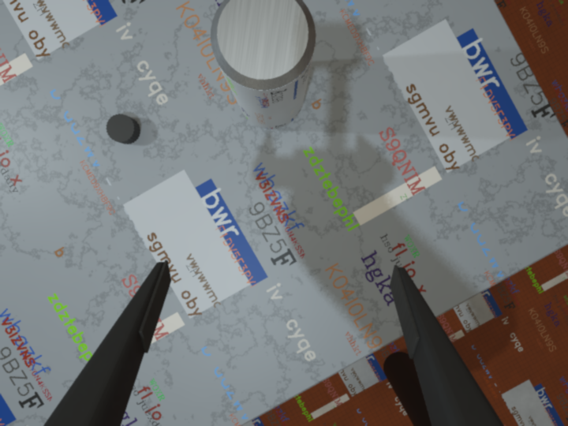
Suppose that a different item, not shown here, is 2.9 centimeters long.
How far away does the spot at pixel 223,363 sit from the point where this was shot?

34.8 centimeters

